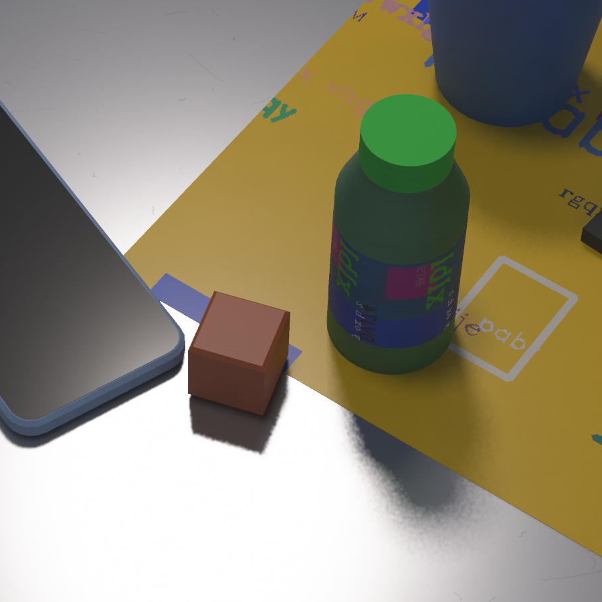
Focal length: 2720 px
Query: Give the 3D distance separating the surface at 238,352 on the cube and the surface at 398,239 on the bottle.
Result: 6.8 cm
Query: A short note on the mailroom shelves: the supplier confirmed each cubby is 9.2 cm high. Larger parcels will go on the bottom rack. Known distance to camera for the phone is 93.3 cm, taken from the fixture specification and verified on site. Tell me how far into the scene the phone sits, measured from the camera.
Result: 93.3 cm
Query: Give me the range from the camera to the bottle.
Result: 85.8 cm
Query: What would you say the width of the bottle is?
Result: 4.3 cm
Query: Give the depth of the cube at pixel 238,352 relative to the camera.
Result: 88.7 cm
